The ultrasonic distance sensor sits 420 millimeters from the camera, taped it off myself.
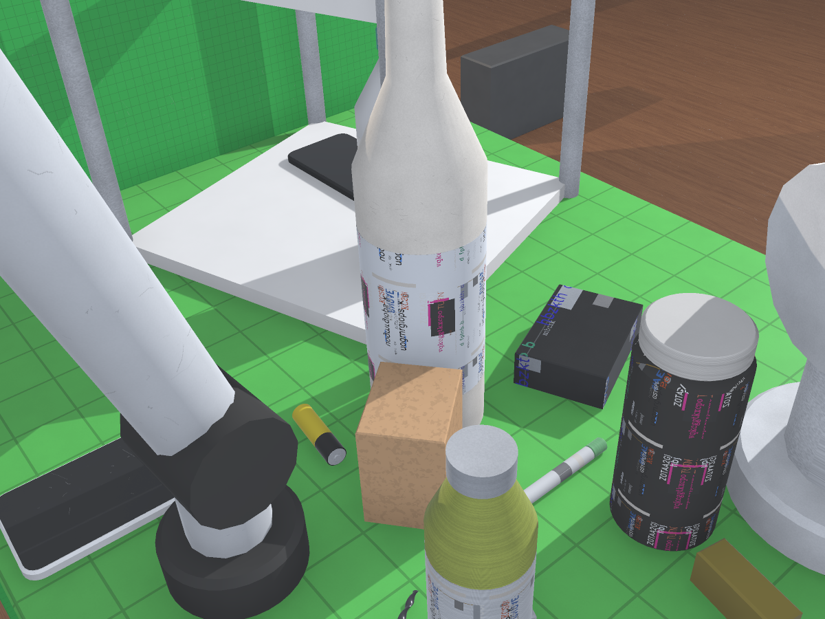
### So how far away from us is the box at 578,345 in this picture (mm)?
596

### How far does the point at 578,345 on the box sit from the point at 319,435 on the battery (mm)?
187

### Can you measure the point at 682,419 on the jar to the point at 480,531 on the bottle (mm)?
129

